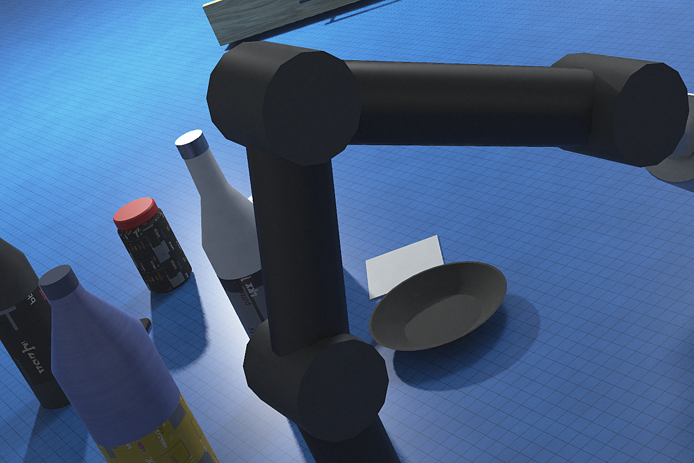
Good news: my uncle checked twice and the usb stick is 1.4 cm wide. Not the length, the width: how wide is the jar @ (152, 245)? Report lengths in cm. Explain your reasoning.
Distance ≈ 161.0 cm
Opposite edges: (131, 257), (174, 234)
Apparent size = √((174 - 131)² + (257 - 234)²) = 49 px
Focal length ≈ 1200 px
Physical size = distance · apparent size / focal length = 161.0 · 49 / 1200 = 6.6 cm
